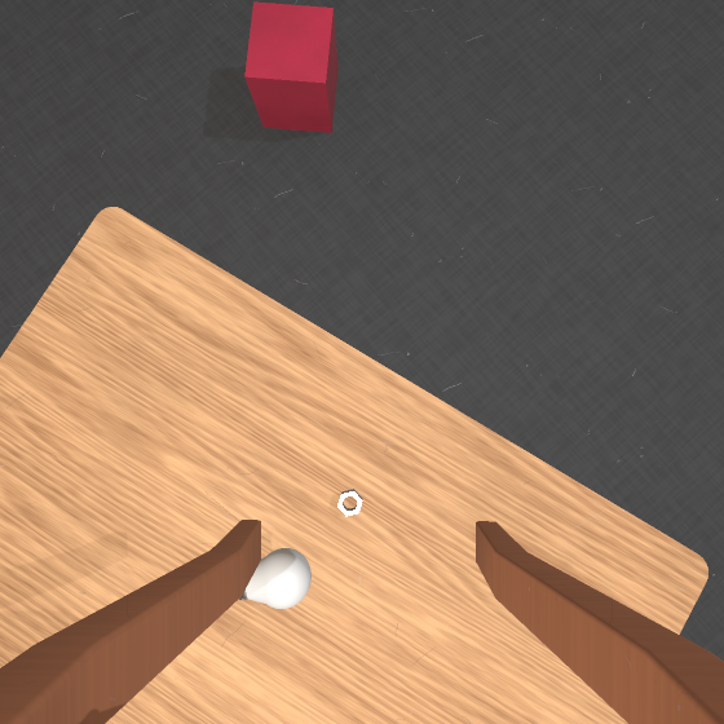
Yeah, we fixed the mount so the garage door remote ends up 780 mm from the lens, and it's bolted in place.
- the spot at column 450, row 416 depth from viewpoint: 262 mm
